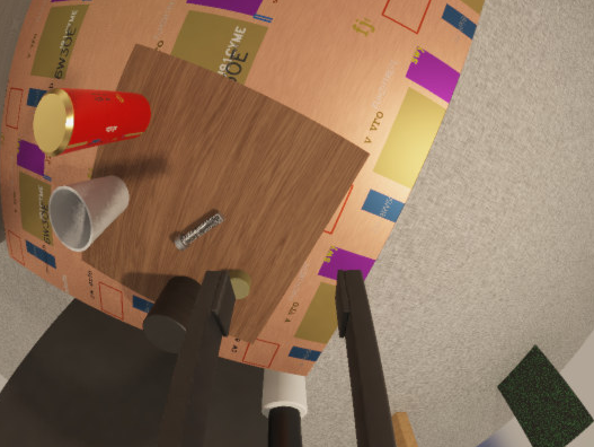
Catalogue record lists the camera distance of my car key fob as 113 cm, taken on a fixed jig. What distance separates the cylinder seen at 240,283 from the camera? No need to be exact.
around 31 cm
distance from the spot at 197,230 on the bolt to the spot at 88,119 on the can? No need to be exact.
around 17 cm
